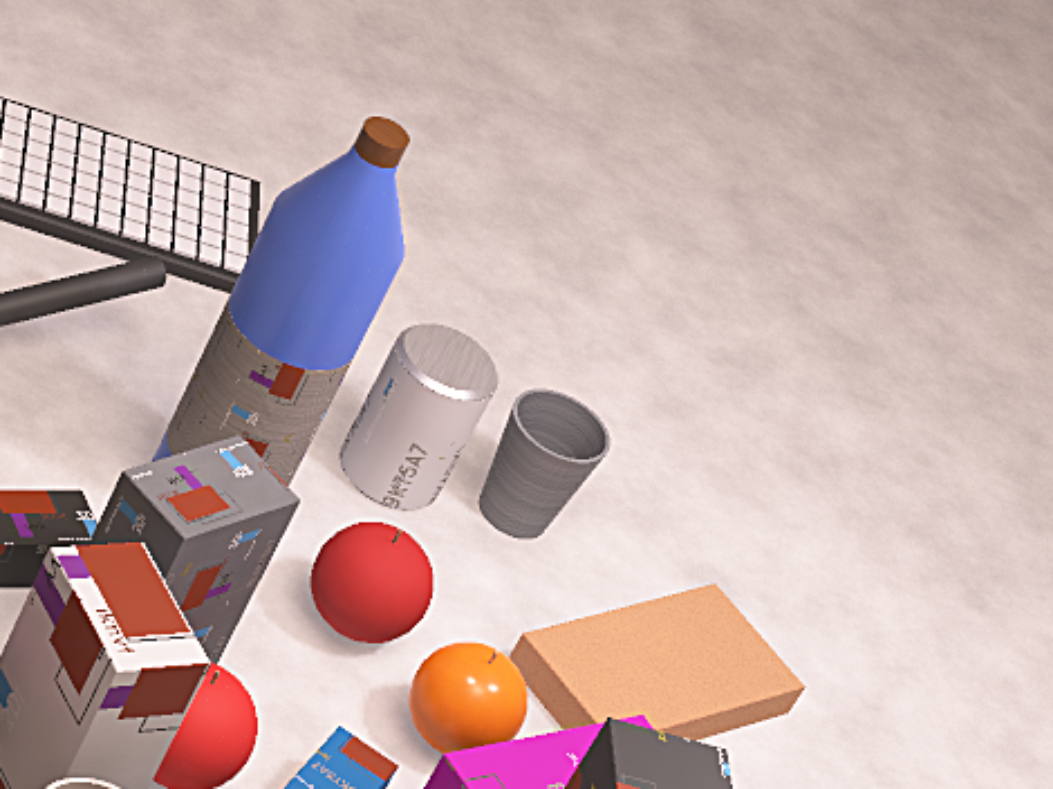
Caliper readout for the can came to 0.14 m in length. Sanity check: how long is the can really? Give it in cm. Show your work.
True span = 14.0 cm (as stated)
Answer: 14.0 cm
